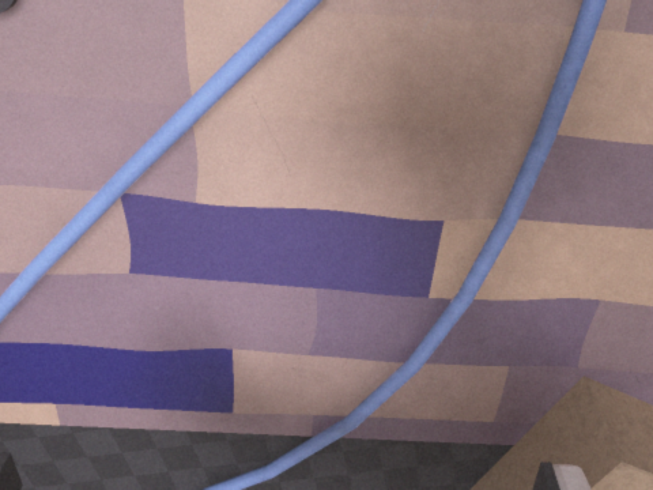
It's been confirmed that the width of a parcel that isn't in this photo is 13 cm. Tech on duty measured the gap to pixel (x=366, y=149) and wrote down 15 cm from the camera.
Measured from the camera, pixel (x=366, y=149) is 15 cm away.
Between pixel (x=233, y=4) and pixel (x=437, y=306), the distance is 9 cm.
